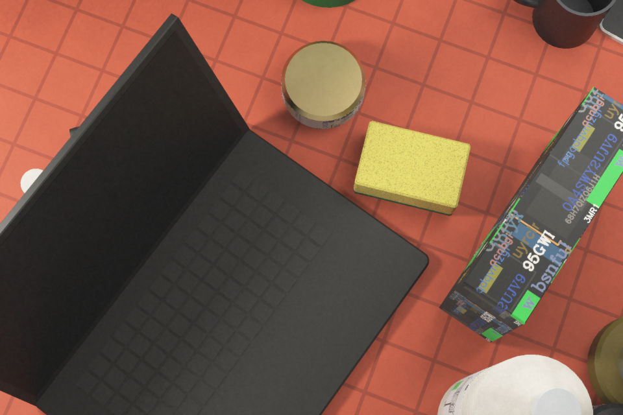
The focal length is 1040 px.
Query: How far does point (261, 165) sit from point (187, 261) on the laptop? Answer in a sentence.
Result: I'd say 4.7 in.
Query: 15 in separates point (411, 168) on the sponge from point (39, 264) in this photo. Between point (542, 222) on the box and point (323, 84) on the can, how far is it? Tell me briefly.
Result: 11.6 in
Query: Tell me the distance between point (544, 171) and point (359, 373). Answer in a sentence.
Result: It comes to 11.4 in.
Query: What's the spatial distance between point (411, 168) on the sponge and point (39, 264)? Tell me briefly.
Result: 15 in, as you mentioned.
